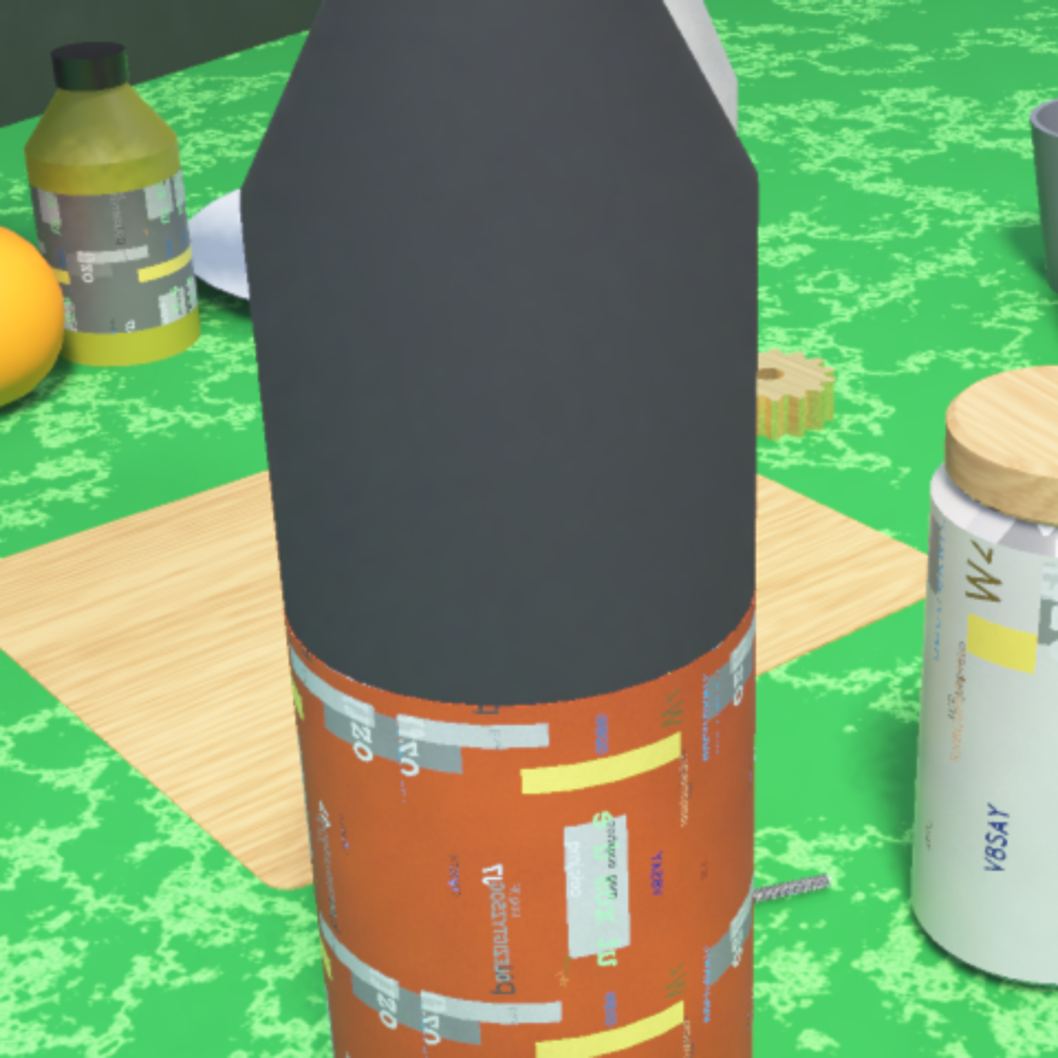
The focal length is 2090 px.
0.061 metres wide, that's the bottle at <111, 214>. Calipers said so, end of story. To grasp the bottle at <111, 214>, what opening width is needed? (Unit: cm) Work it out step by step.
True size = 6.1 cm (from the question)
Answer: 6.1 cm
